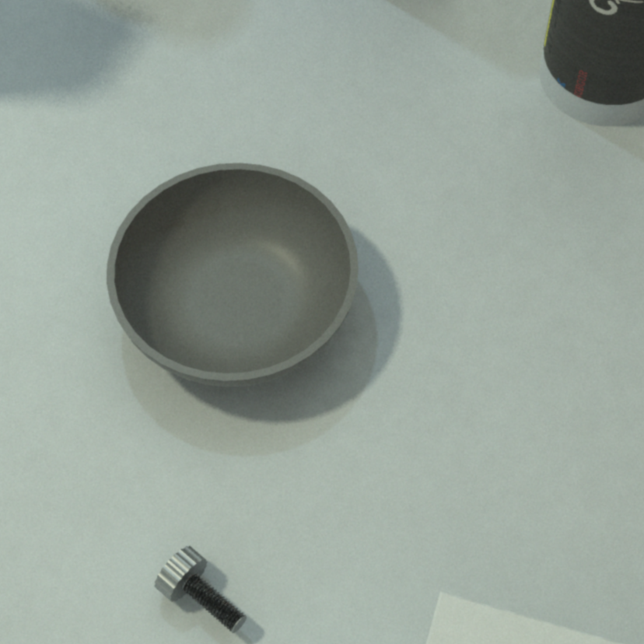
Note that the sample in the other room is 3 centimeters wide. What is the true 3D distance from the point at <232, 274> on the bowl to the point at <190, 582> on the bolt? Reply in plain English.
The distance from the point at <232, 274> on the bowl to the point at <190, 582> on the bolt is 13.2 centimeters.
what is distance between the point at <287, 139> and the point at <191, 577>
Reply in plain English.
A string stretched from the point at <287, 139> to the point at <191, 577> would measure 20 centimeters.
